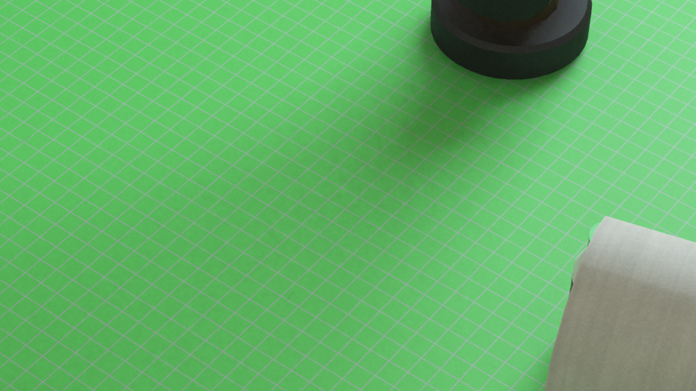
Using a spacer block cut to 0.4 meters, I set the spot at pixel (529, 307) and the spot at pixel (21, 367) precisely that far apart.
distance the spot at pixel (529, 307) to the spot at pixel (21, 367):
0.4 meters
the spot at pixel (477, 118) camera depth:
1.6 meters
